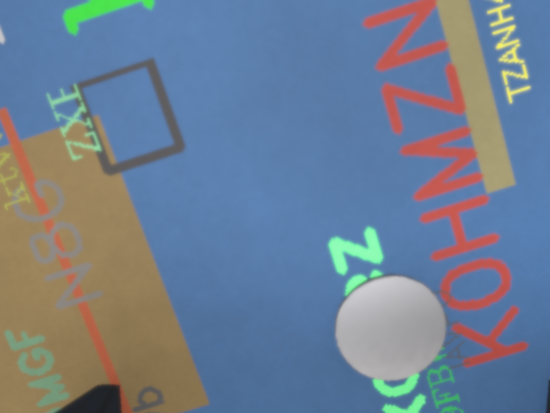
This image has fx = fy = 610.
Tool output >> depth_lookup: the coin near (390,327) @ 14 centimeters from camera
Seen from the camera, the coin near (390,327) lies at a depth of 14 centimeters.
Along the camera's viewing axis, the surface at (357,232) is 13.8 centimeters out.
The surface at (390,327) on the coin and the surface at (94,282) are 6.9 centimeters apart.
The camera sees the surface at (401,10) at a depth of 12.7 centimeters.
